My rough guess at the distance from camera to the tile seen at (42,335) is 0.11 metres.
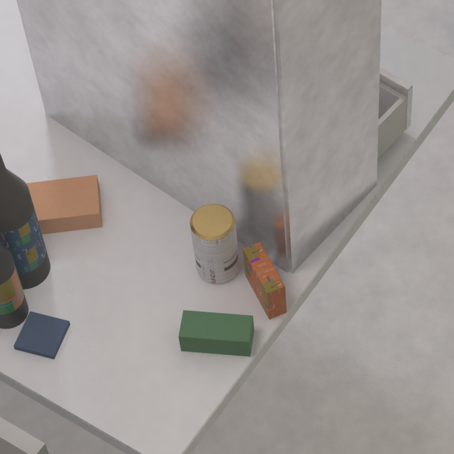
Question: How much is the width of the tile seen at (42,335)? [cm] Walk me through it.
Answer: Depth ~ 221.1 cm
Endpoints: (21, 329), (62, 340)
Size in the image = sqrt((62 - 21)**2 + (340 - 329)**2) = 42 px
Focal length ~ 1500 px
Actual size = depth * size in the image / focal length = 221.1 * 42 / 1500 = 6.2 cm
